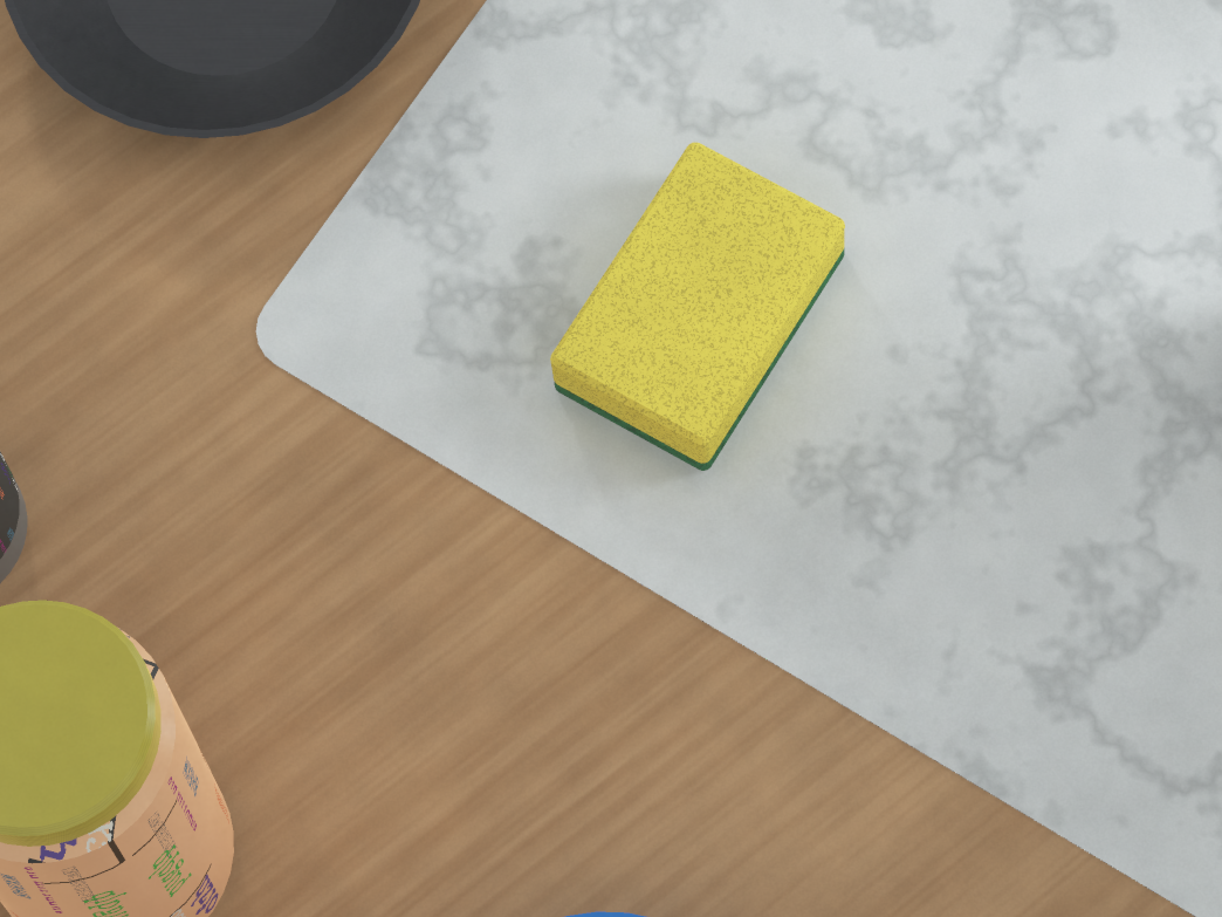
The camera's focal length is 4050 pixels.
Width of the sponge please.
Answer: 0.2 ft
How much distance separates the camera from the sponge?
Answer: 4.3 ft
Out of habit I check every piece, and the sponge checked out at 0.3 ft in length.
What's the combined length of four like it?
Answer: 1.2 ft
